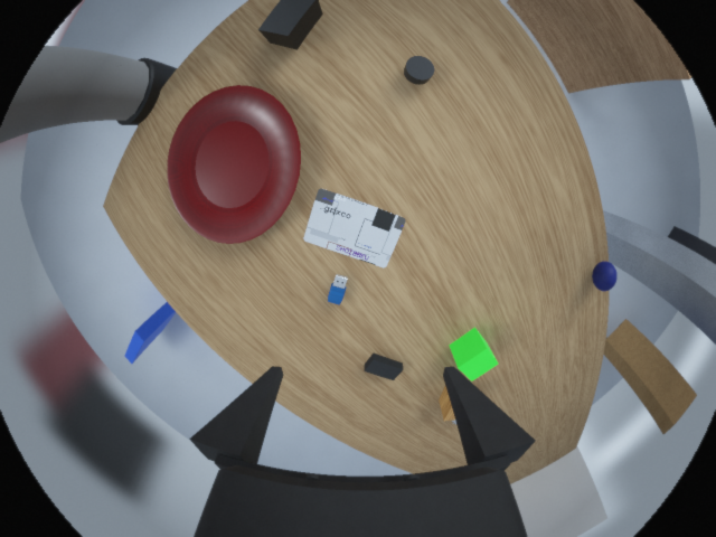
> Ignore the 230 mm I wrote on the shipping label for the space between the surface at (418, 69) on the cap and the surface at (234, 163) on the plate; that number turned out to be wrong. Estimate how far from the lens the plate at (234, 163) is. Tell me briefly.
It's roughly 195 mm from the lens.
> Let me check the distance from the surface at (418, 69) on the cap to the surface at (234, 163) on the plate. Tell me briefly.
They're about 189 mm apart.
